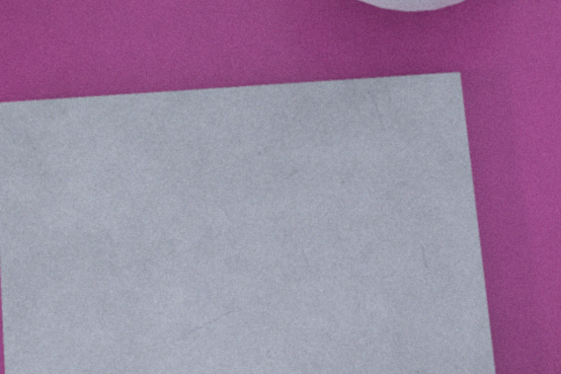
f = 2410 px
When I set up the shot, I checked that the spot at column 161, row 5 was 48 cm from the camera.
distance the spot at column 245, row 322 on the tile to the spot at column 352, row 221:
3 cm
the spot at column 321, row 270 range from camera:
46 cm
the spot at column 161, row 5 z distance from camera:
48 cm
